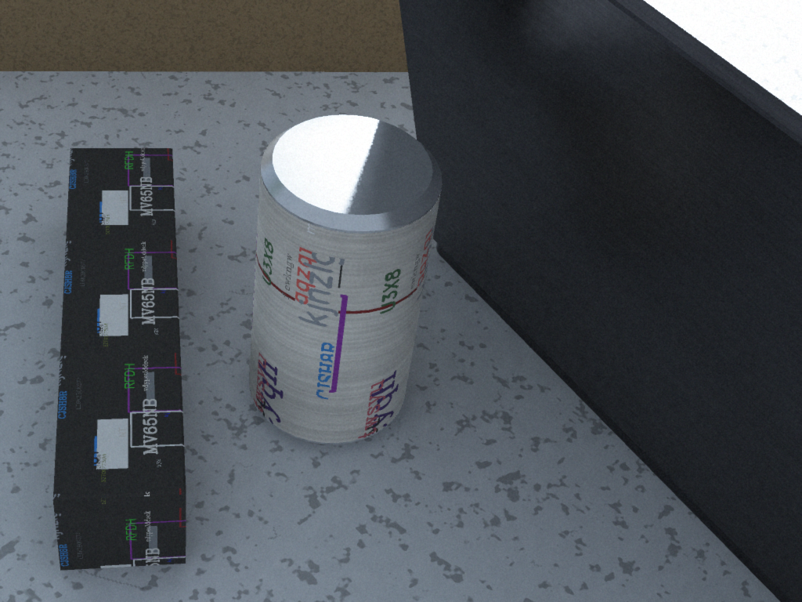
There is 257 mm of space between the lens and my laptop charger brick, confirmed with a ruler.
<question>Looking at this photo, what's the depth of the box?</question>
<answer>495 mm</answer>
